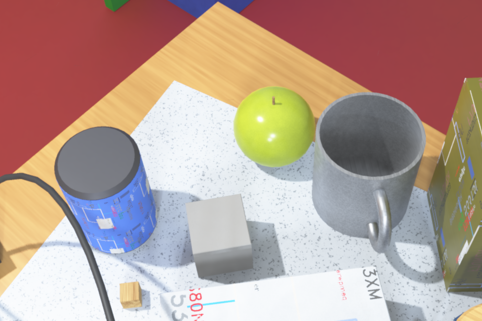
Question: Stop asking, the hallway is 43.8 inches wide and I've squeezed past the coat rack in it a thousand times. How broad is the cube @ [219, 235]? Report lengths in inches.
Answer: 2

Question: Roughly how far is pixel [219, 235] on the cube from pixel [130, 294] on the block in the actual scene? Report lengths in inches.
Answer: 3.7

